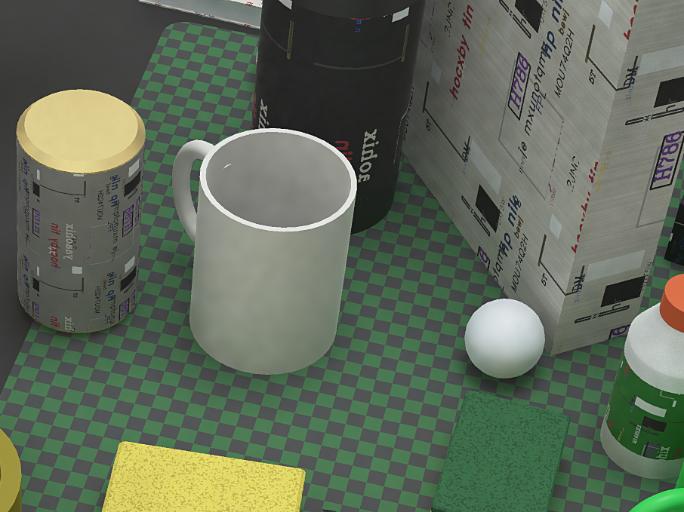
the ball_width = 4.2 cm.
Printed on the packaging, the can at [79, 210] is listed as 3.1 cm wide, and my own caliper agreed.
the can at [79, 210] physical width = 3.1 cm.
